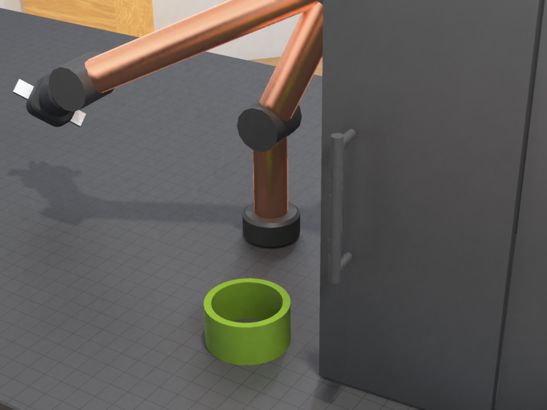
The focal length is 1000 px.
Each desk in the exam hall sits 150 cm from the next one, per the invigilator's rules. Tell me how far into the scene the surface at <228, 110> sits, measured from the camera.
162.3 cm.

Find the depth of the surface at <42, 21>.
204 cm.

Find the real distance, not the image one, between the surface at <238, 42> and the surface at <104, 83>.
311.1 cm.

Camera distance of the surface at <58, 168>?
144.5 cm.

